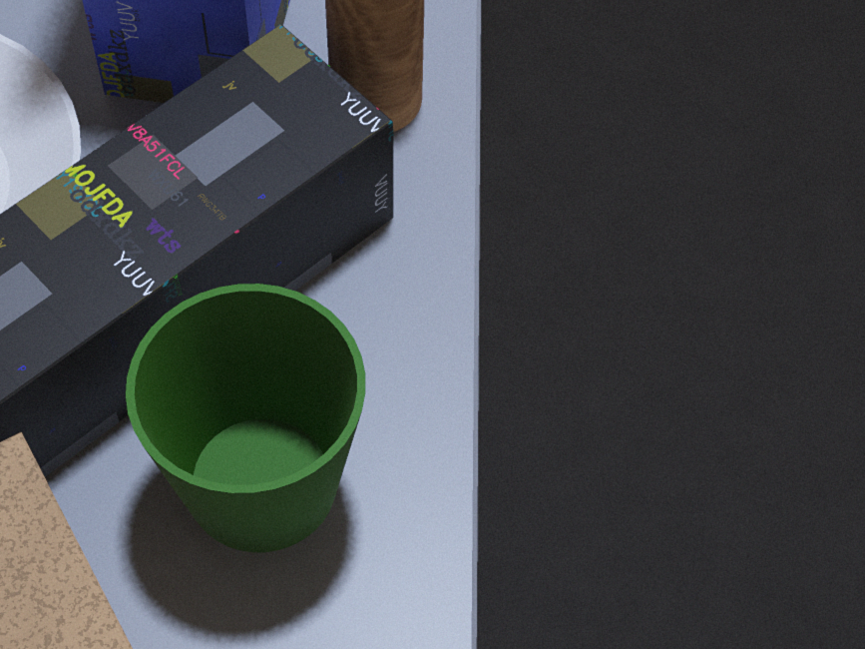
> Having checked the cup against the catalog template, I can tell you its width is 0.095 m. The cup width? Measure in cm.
9.5 cm
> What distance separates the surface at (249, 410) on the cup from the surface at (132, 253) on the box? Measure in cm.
roughly 9.1 cm
